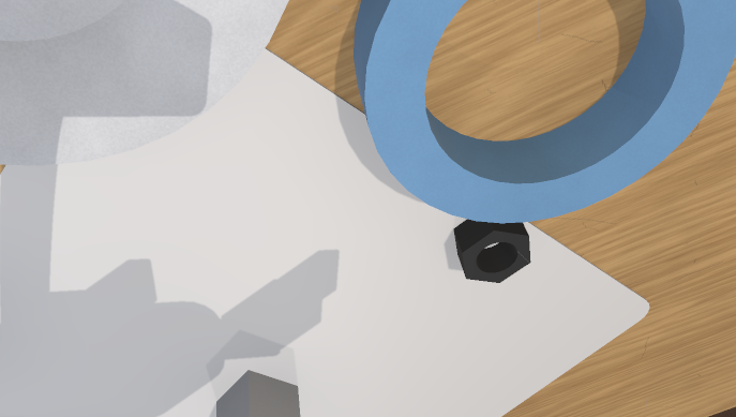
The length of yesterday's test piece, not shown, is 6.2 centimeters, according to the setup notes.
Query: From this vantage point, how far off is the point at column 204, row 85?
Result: 18.8 centimeters.
